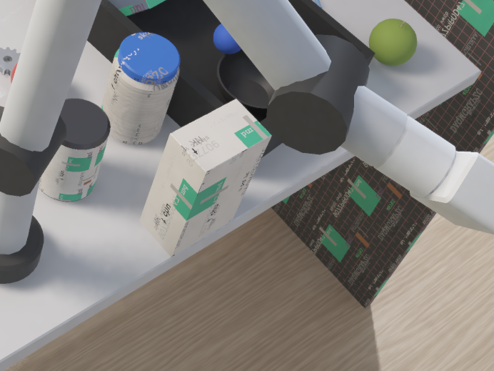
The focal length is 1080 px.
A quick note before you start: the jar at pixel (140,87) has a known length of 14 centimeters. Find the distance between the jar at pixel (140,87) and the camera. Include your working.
Real size ≈ 14.0 cm (as stated)
Edge pixels: (121, 141), (157, 34)
Size in pixels = √((157 − 121)² + (141 − 34)²) = 113 px
Distance = focal length × real size / size in pixels = 1080 × 14.0 / 113 = 133.8 cm
